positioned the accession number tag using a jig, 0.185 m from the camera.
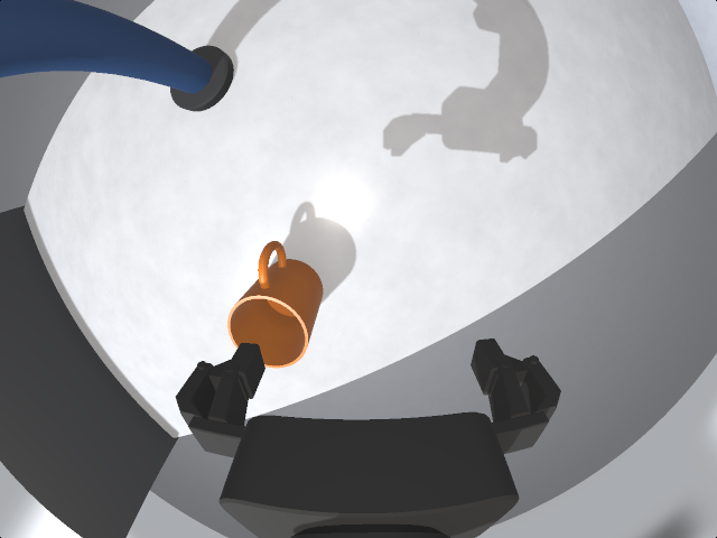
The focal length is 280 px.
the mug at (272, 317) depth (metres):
0.347
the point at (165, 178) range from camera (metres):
0.308
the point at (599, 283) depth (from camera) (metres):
1.154
